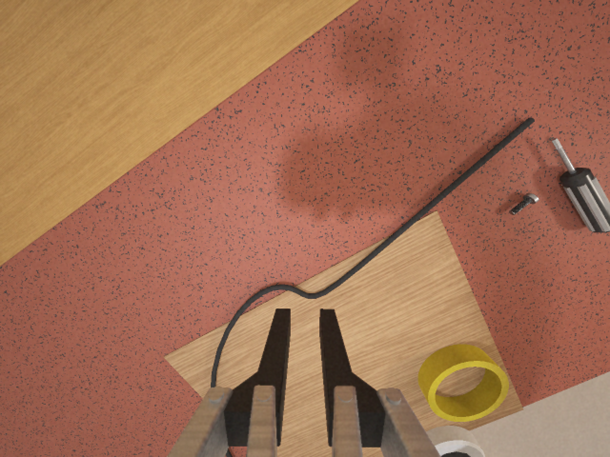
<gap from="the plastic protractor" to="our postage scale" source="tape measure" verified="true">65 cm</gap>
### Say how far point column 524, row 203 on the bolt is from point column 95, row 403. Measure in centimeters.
55.1

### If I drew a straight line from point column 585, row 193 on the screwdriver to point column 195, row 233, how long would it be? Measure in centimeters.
37

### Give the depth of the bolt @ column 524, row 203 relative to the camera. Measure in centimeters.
21.6

